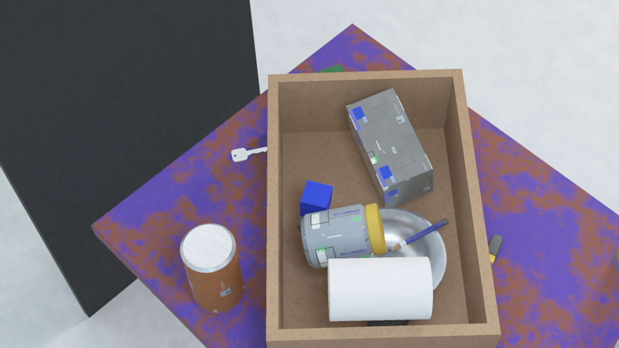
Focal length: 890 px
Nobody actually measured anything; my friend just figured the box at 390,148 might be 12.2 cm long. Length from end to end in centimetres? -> ~14.3 cm
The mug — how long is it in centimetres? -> ~11.3 cm
